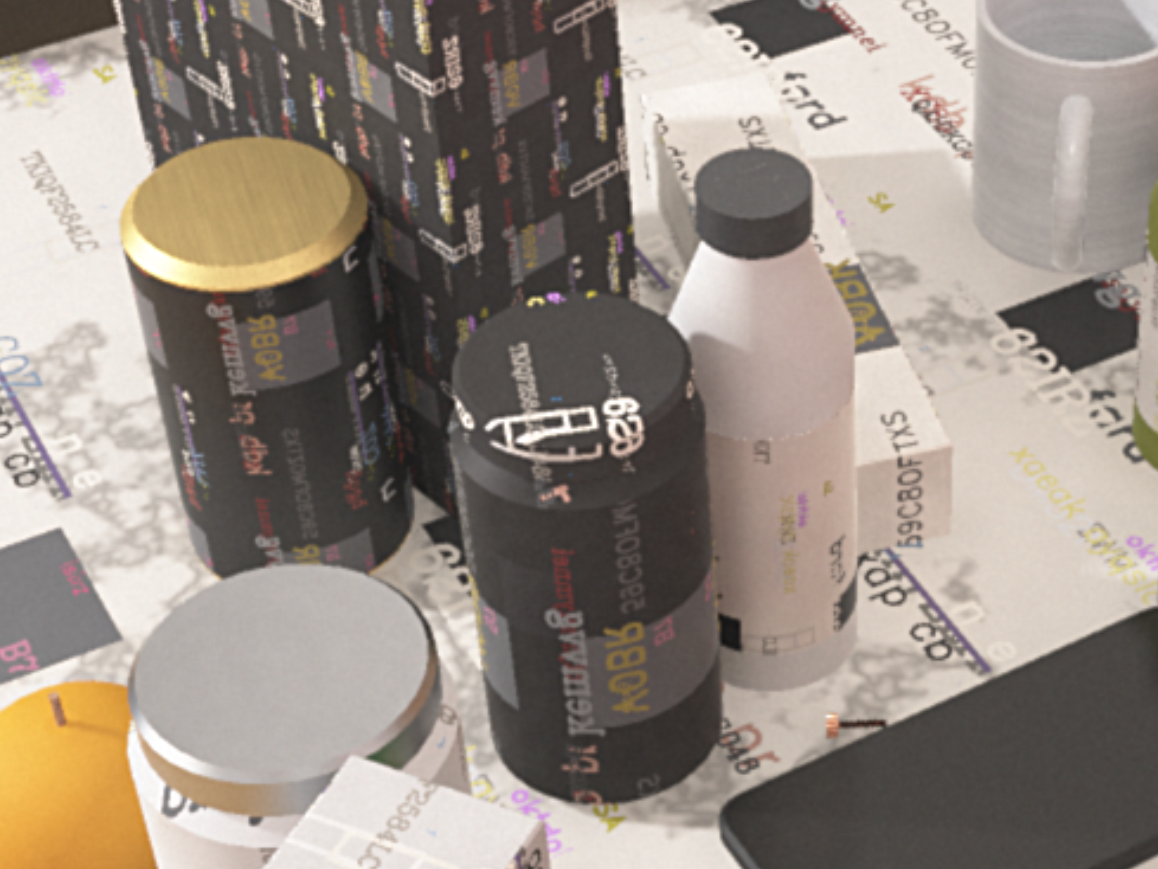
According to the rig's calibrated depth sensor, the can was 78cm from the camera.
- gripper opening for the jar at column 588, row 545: 6cm
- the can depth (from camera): 78cm
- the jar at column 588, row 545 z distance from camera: 72cm
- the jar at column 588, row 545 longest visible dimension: 14cm
